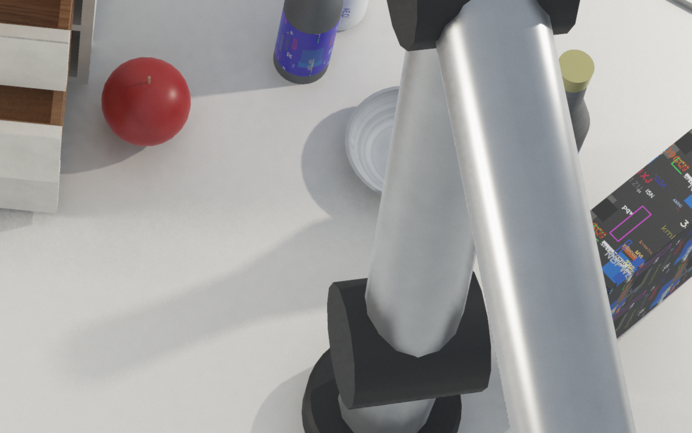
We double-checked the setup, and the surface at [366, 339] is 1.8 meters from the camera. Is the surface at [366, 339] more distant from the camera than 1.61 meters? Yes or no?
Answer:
yes
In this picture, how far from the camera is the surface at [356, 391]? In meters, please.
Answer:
1.81 meters
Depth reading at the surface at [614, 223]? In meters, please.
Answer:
1.87 meters
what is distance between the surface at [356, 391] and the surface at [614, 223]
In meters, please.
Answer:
0.21 meters
